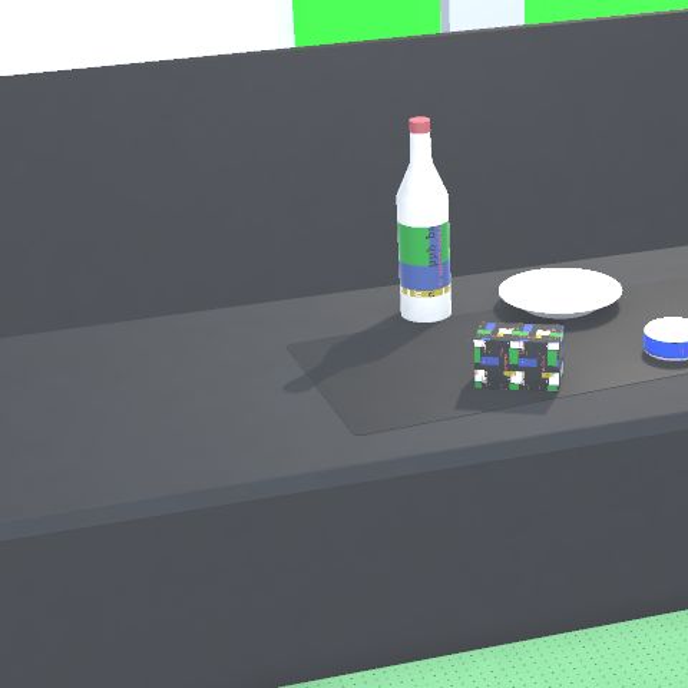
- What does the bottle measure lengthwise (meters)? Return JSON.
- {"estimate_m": 0.31}
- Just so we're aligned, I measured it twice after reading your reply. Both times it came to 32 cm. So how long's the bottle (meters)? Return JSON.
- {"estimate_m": 0.32}
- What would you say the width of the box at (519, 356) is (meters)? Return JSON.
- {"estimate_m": 0.13}
